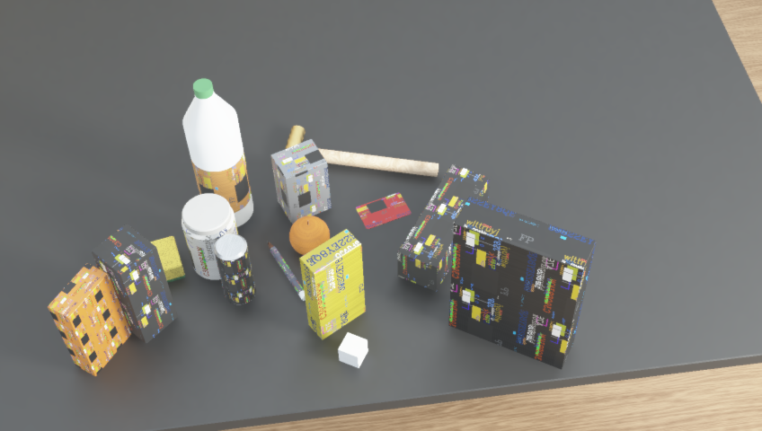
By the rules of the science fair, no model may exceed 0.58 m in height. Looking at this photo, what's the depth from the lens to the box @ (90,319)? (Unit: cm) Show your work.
Physical size ≈ 10.0 cm
Edges: (61, 333), (119, 305)
Apparent size = √((119 − 61)² + (333 − 305)²) = 64 px
Focal length ≈ 1080 px
Depth = focal length × physical size / apparent size = 1080 × 10.0 / 64 = 168.8 cm
